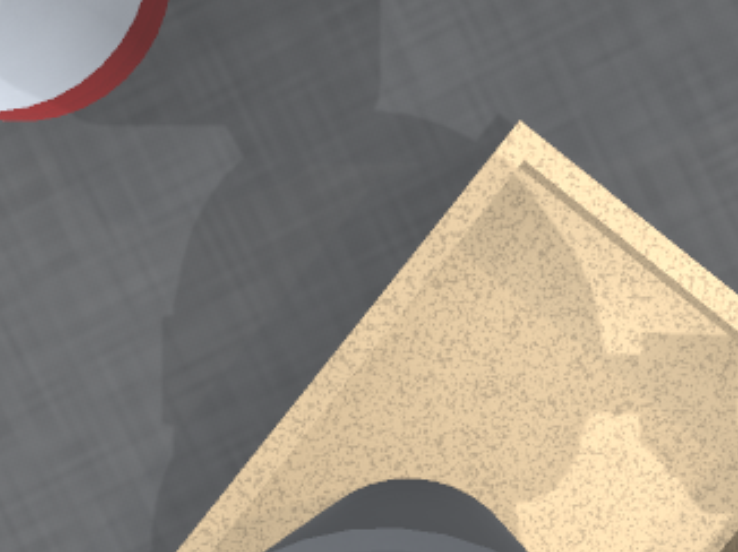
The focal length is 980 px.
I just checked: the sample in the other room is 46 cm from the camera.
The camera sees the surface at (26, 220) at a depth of 21 cm.
